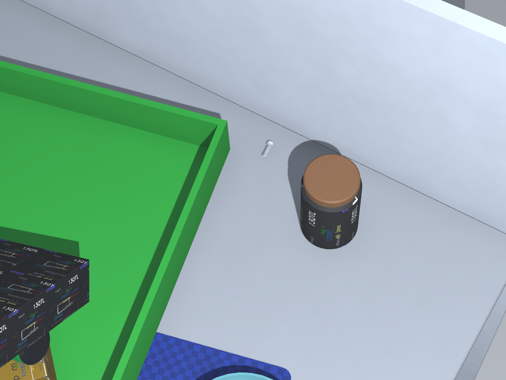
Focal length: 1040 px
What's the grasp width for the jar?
The physical width of the jar comes out to 0.08 m.

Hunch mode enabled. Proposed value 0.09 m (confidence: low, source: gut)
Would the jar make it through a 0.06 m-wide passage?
no

